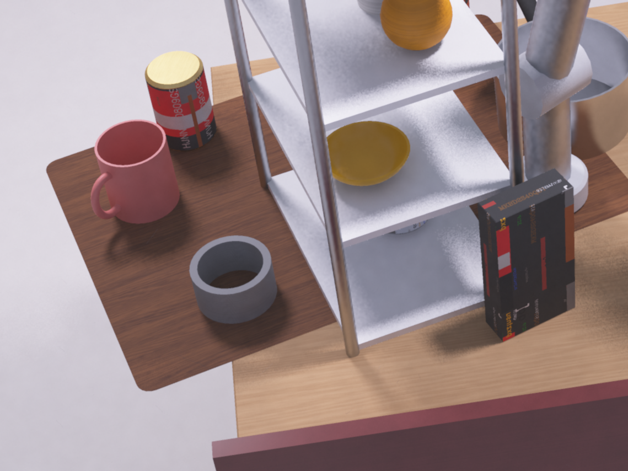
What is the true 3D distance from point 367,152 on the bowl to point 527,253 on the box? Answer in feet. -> 0.7ft.
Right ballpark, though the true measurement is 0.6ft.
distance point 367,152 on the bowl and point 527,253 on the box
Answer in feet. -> 0.6ft.
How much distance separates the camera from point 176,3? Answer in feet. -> 9.6ft.
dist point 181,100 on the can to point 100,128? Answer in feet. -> 3.3ft.
